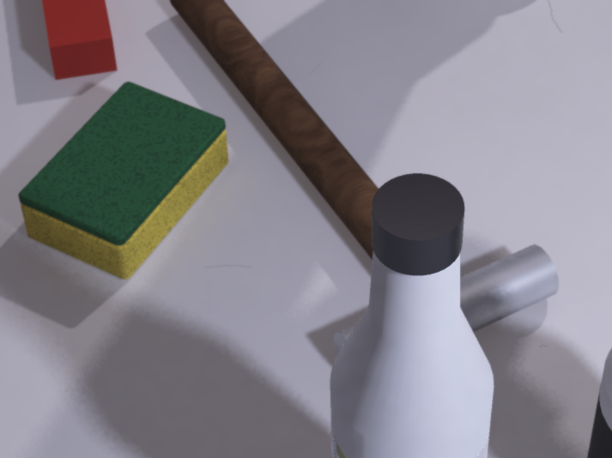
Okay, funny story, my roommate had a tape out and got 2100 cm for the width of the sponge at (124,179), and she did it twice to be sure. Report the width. Roughly 7 cm. The 2100 cm figure must have the wrong number or unit.
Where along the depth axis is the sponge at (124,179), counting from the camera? about 81.9 cm
